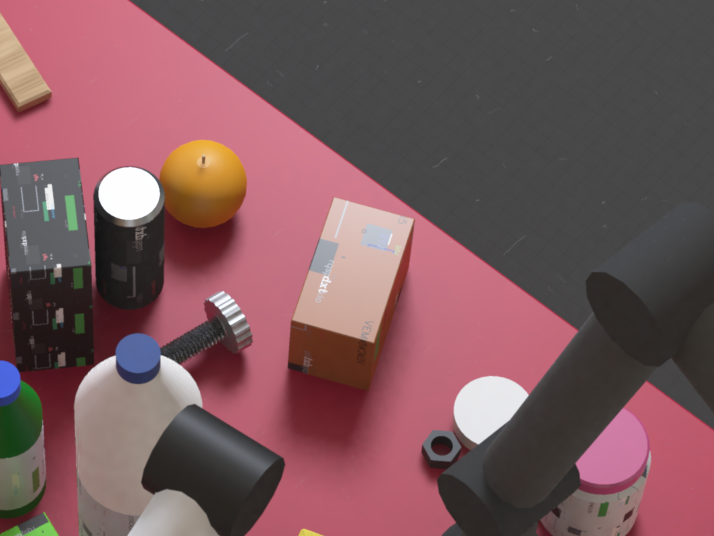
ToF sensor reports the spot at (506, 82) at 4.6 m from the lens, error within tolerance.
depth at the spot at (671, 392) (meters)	4.4
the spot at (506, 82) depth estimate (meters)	4.6
